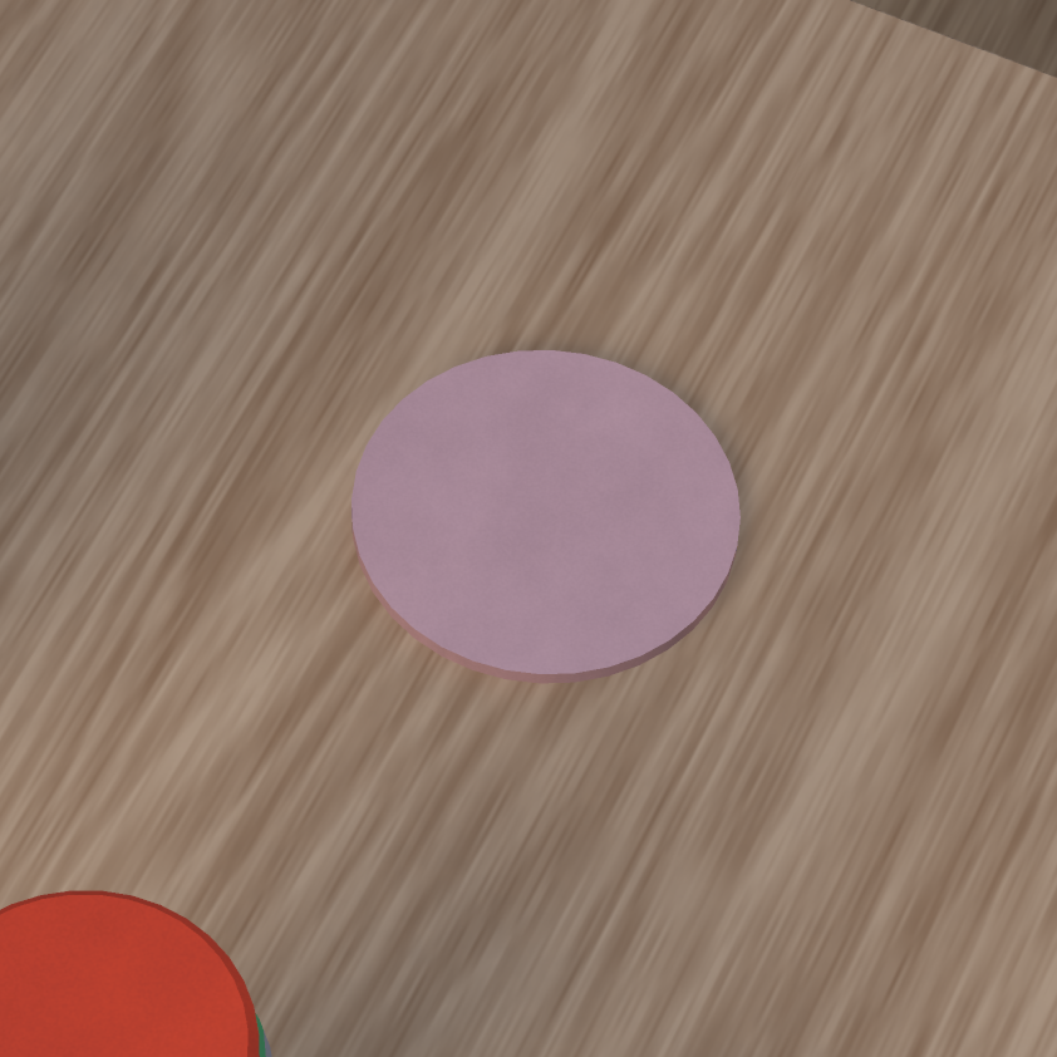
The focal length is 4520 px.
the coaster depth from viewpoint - 105 cm
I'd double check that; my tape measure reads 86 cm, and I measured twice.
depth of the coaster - 86 cm
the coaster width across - 7 cm
